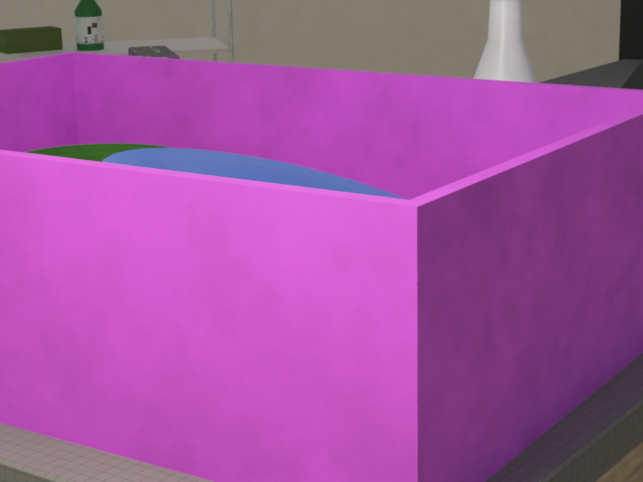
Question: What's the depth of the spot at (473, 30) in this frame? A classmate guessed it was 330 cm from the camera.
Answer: 361.5 cm

